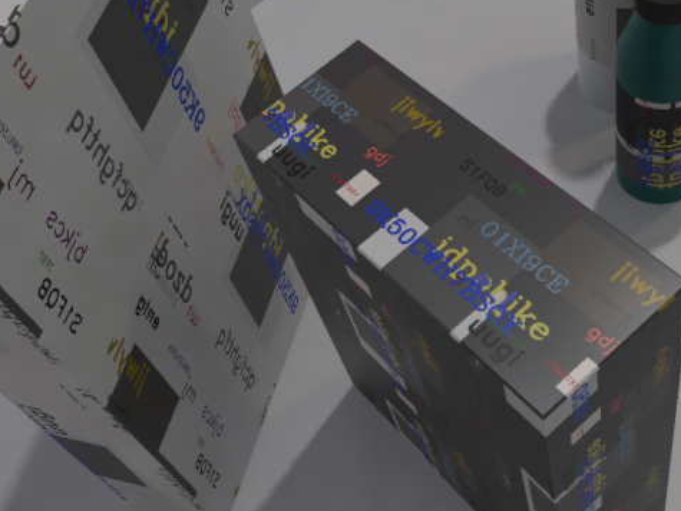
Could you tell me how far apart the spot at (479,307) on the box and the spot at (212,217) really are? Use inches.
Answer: ~7 inches.
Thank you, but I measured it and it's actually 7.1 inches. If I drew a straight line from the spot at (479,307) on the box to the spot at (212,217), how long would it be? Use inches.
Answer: 7.1 inches.
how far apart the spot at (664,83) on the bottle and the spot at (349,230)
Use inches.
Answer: ~8.7 inches.
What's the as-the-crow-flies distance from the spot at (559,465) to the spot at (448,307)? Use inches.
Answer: ~2.4 inches.
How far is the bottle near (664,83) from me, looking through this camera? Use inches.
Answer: ~18.8 inches.
